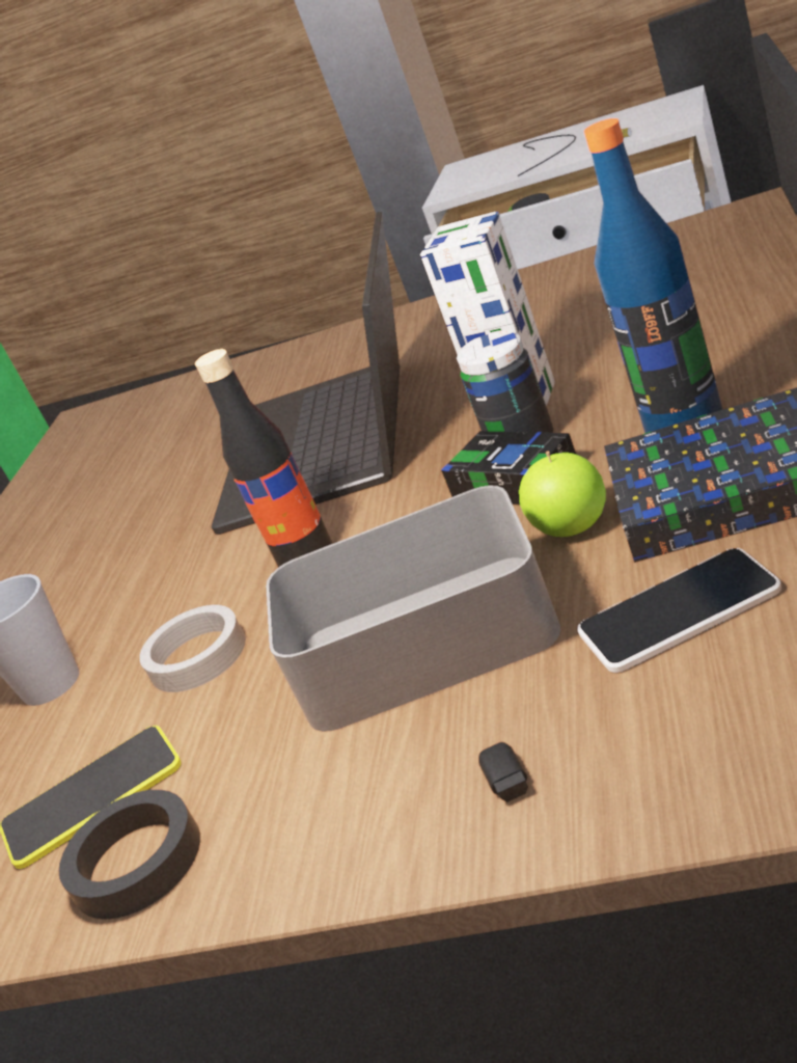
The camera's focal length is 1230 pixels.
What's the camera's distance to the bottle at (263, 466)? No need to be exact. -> around 114 centimetres
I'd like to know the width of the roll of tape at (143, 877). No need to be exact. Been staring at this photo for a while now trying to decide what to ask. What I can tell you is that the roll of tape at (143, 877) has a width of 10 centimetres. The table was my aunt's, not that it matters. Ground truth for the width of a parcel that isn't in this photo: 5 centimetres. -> 10 centimetres
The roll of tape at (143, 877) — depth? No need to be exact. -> around 86 centimetres
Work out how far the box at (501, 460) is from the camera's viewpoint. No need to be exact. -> around 116 centimetres
